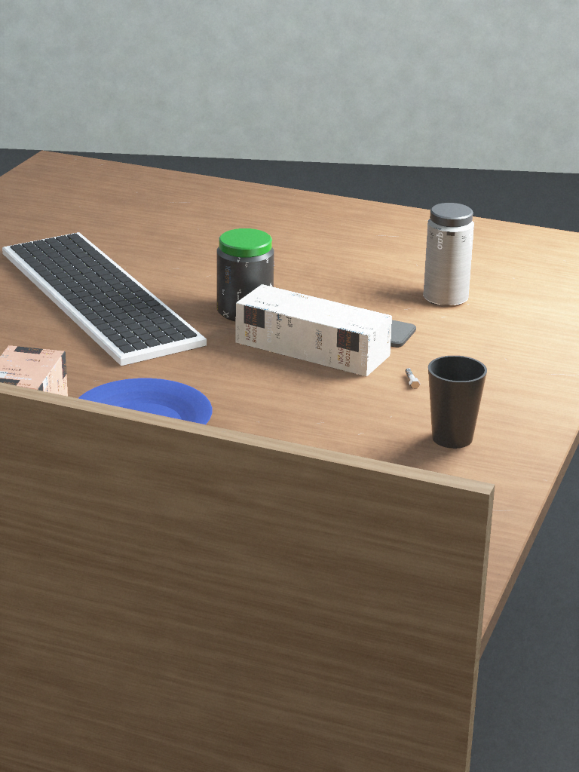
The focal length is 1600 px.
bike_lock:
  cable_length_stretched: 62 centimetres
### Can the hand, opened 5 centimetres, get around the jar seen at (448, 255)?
No

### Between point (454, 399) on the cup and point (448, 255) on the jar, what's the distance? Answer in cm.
42

